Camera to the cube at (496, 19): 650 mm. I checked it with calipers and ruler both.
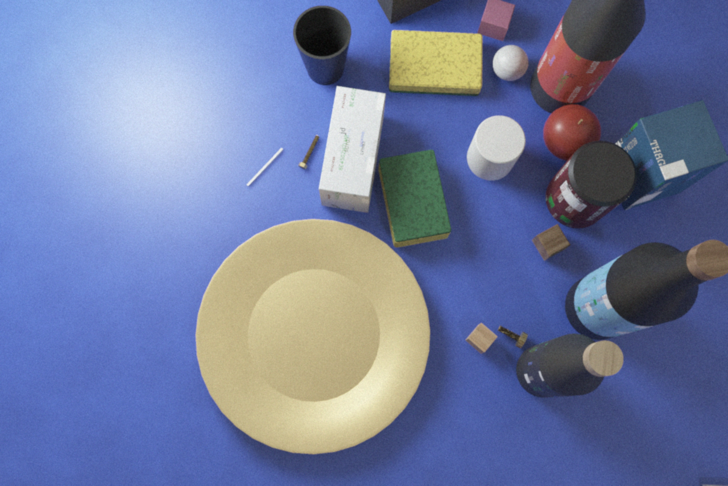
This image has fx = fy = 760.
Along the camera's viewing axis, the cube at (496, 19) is 650 mm out.
